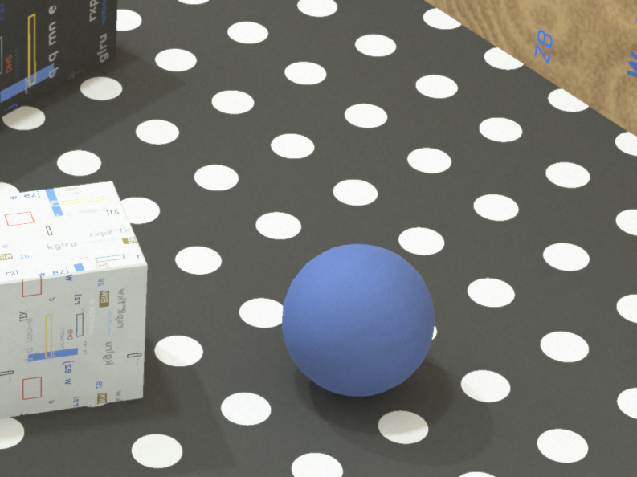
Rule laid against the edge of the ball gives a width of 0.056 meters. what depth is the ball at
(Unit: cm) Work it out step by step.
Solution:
Actual span ≈ 5.6 cm (as stated)
Edge pixels: (289, 354), (425, 286)
Span in pixels = √((425 - 289)² + (354 - 286)²) = 152 px
Focal length ≈ 2410 px
Depth = focal length · actual span / span in pixels = 2410 · 5.6 / 152 = 88.8 cm
